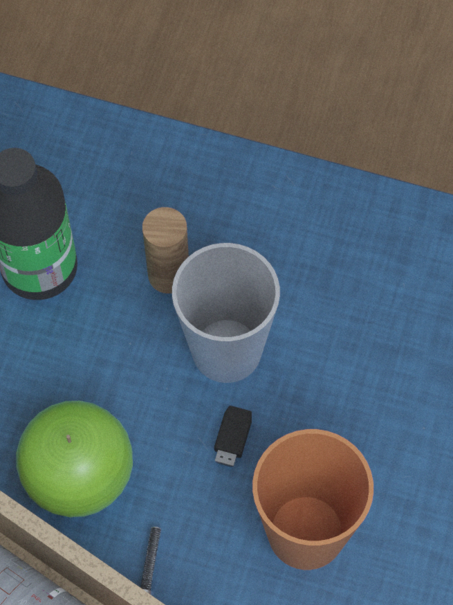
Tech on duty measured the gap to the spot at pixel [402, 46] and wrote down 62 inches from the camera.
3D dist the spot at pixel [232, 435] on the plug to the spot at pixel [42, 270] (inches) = 6
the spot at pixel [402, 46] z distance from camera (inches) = 62
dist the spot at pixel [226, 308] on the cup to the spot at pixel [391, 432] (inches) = 5
